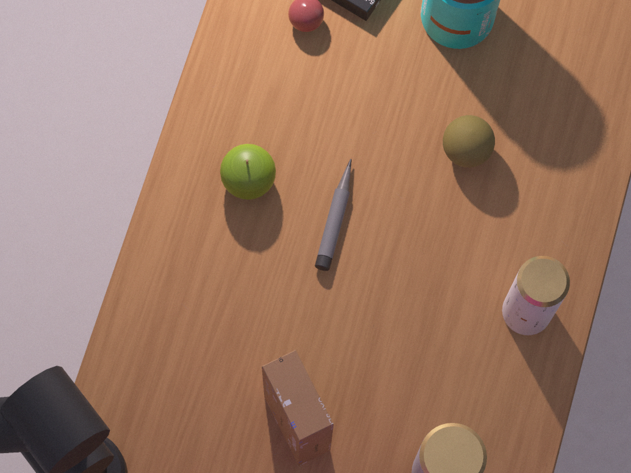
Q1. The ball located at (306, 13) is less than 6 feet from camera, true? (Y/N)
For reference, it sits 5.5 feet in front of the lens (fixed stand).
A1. Y

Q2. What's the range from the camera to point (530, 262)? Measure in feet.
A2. 5 feet

